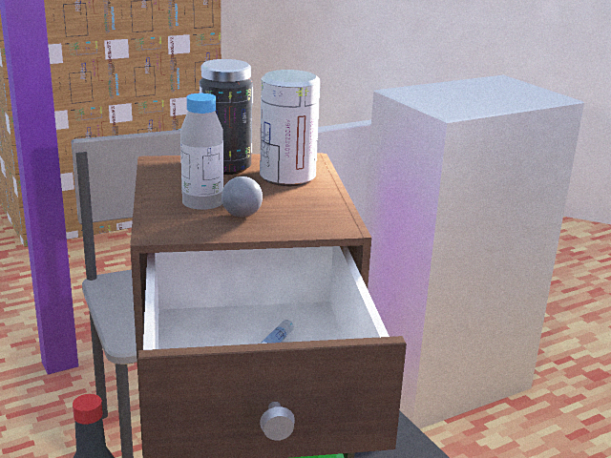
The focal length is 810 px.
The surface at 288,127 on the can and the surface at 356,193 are 271.8 centimetres apart.
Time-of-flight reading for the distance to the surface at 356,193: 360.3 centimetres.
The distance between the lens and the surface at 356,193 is 360.3 centimetres.
